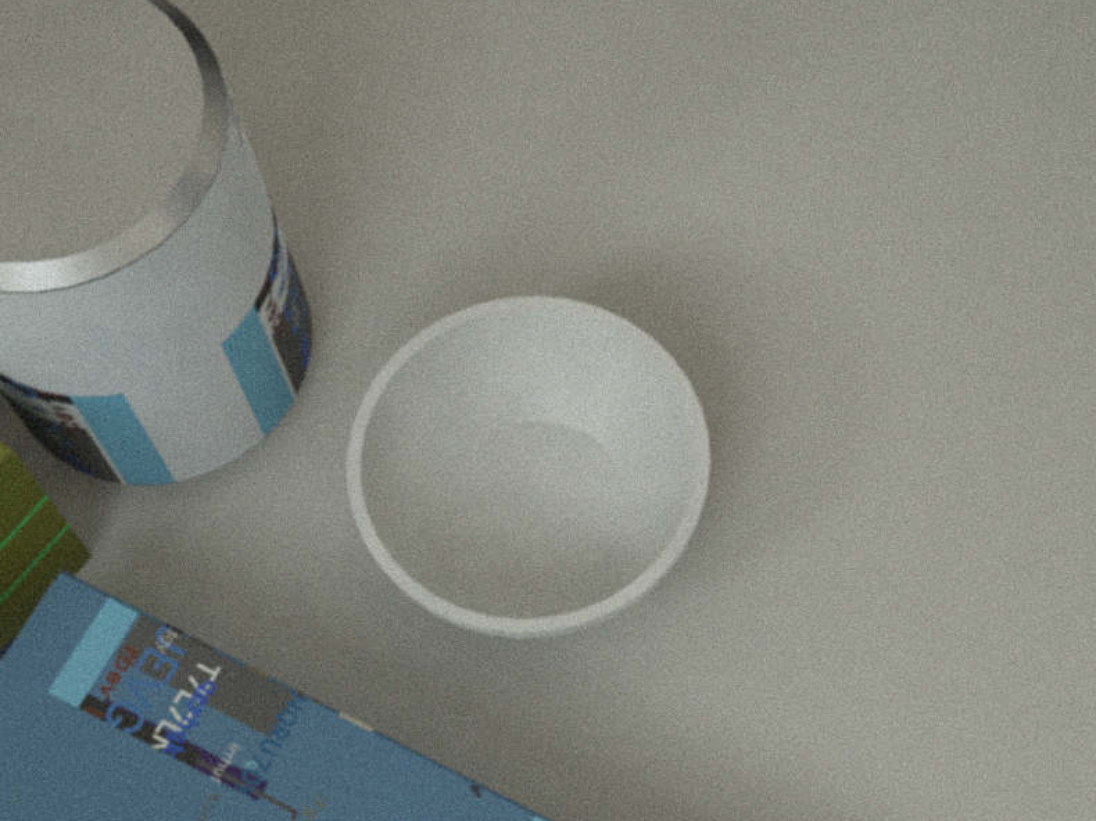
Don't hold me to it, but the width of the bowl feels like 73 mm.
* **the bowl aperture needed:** 81 mm
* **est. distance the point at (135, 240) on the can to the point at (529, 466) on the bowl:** 125 mm
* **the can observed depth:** 434 mm
